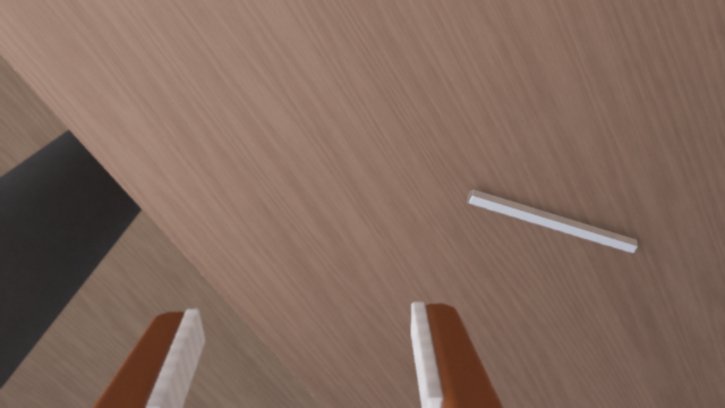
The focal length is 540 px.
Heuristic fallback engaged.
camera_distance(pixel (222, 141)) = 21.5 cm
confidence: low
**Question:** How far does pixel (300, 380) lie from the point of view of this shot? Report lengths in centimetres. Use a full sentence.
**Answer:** The depth of pixel (300, 380) is 28.1 cm.

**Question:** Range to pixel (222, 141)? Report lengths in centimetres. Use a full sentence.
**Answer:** Relative to the camera, pixel (222, 141) sits at a depth of 21.9 cm.

